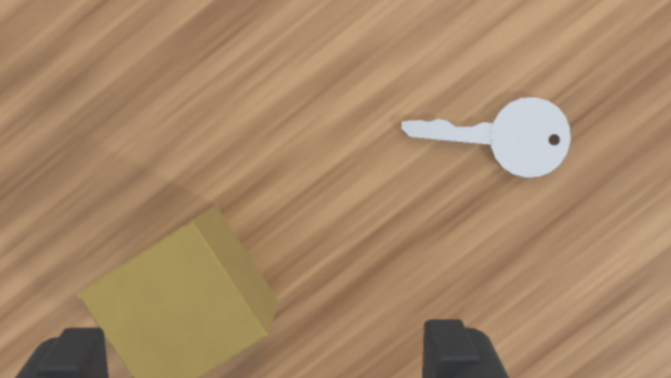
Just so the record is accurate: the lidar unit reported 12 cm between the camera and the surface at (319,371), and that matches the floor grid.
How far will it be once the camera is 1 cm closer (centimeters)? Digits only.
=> 11
